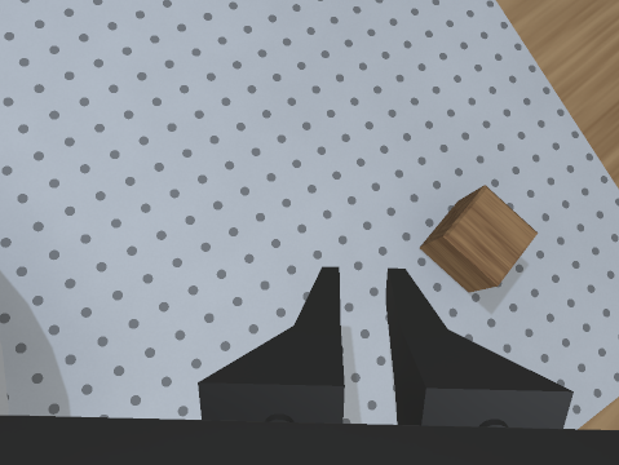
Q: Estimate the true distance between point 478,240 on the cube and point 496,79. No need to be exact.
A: 8 cm
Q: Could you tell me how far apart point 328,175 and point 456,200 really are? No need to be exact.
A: 5 cm
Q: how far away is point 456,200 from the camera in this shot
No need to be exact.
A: 22 cm
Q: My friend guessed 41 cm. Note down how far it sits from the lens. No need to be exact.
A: 22 cm
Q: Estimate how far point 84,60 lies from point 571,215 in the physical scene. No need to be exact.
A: 19 cm
